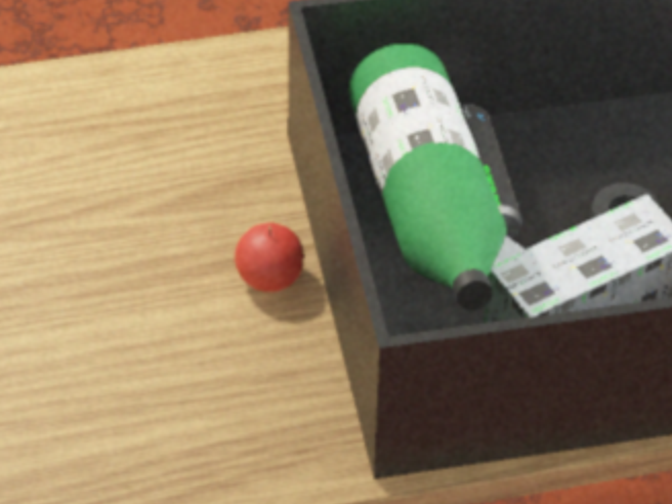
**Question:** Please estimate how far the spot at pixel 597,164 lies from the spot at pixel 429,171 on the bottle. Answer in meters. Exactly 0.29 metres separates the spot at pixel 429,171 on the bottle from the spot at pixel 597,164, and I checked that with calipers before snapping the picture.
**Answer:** 0.29

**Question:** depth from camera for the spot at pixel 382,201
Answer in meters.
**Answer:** 2.47

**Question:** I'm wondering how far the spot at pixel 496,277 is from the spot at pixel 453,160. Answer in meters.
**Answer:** 0.1

